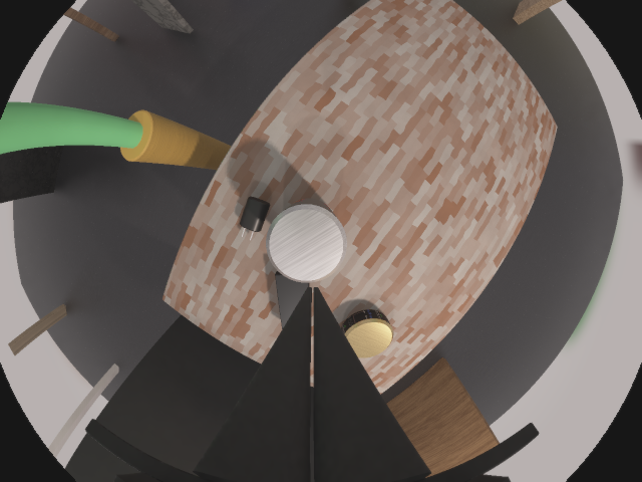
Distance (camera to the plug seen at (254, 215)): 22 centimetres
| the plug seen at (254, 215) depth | 22 centimetres |
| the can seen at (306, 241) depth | 16 centimetres |
